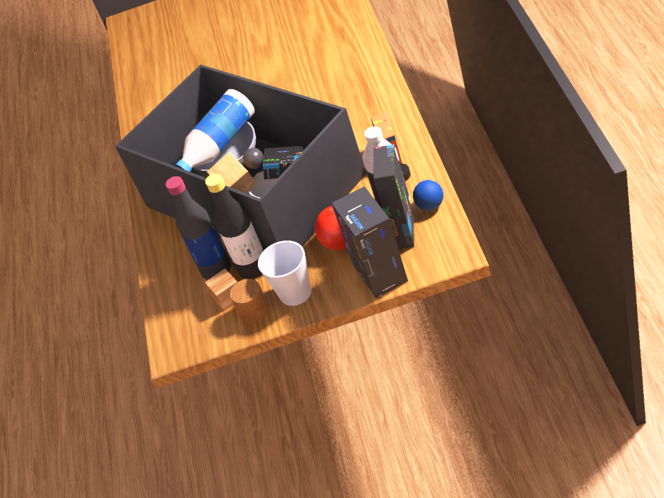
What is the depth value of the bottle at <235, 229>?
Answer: 1.95 m
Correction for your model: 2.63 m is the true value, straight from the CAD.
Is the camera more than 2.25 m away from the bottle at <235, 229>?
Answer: yes
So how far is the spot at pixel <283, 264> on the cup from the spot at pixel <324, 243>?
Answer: 0.12 m
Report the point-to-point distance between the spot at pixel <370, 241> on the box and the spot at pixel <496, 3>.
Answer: 1.01 m
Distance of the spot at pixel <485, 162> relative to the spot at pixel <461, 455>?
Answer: 1.24 m
